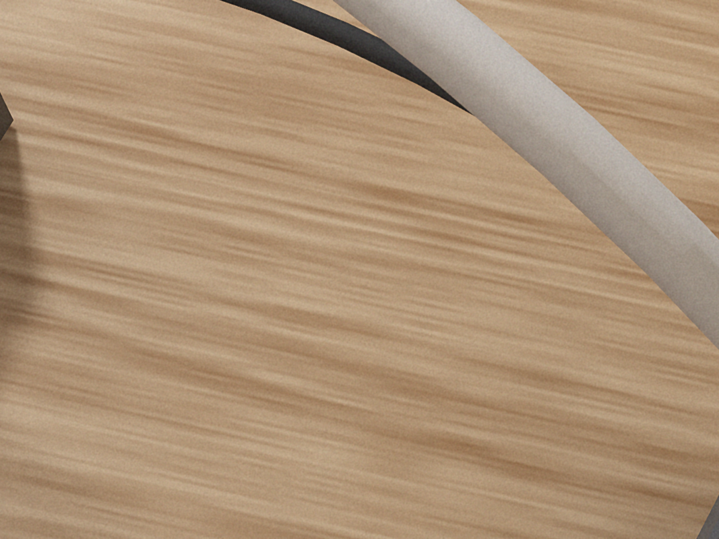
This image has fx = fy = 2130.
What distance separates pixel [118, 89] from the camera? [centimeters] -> 62.5 cm
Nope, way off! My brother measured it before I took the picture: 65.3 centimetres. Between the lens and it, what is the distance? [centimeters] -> 65.3 cm
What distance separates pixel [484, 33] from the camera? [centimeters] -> 34.6 cm
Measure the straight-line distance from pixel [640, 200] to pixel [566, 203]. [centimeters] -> 29.5 cm
